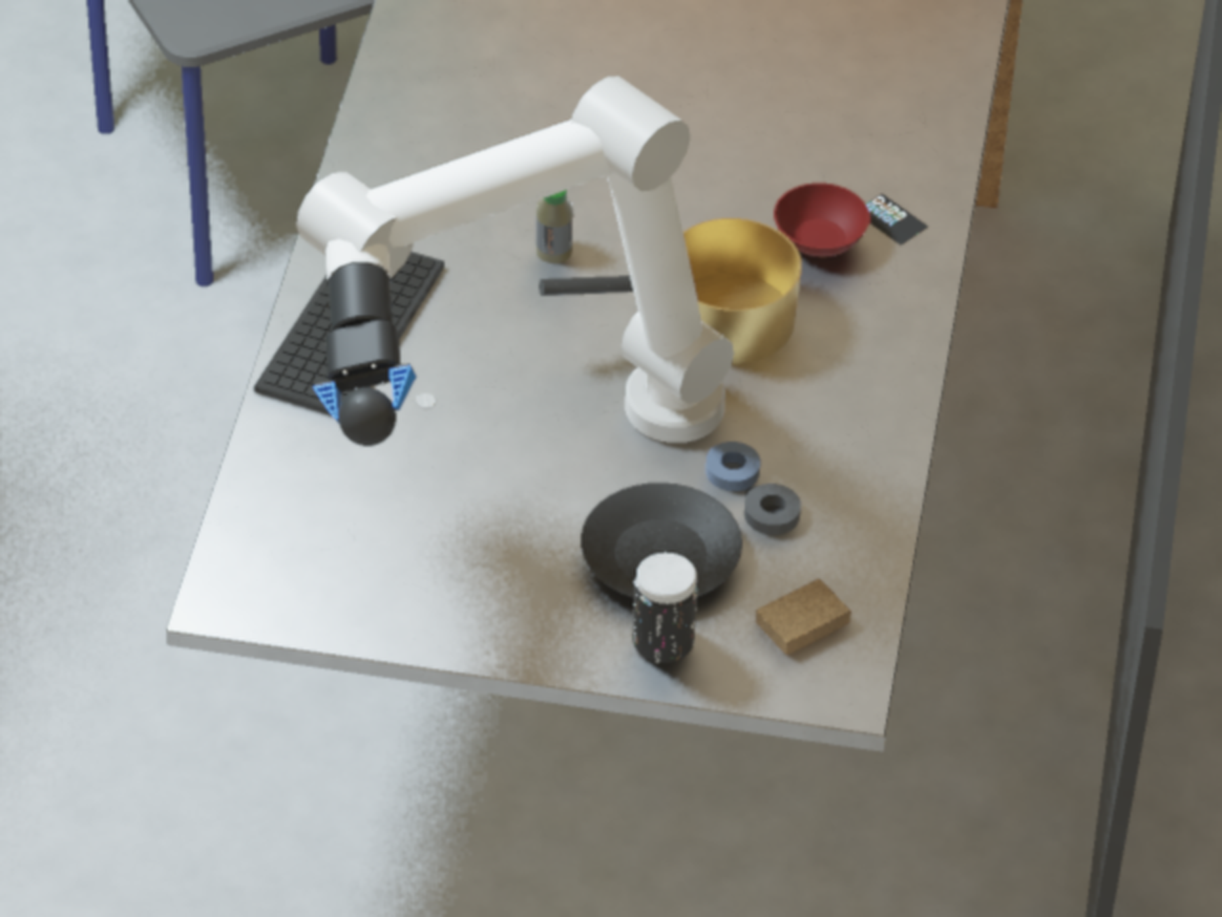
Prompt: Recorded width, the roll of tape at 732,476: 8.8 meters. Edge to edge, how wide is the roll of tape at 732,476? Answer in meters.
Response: Roughly 0.06 meters. The 8.8 meters figure must have the wrong number or unit.

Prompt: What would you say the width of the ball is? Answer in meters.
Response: about 0.06 meters

